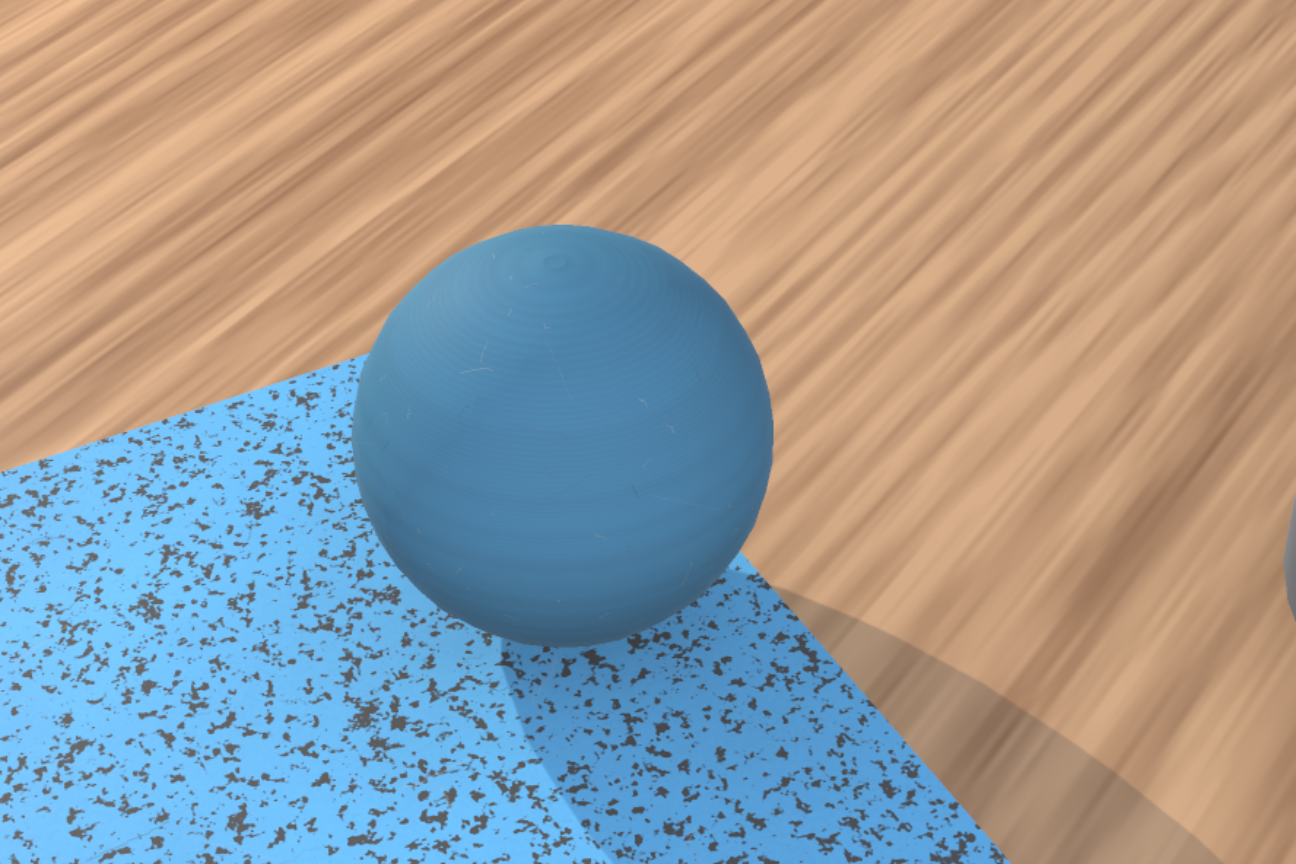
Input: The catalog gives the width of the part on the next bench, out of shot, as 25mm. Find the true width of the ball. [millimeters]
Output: 55 mm
